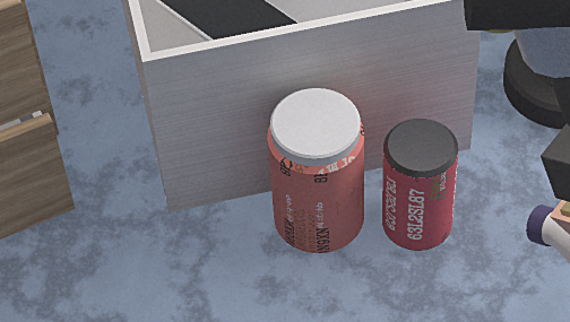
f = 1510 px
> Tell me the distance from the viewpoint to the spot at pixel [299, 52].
about 130.5 centimetres
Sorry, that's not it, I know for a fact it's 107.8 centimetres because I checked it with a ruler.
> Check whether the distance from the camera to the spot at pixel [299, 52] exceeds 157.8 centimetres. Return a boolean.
false
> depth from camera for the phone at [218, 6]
about 120.5 centimetres
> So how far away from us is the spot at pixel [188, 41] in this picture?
about 129.9 centimetres
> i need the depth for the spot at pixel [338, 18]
about 106.5 centimetres
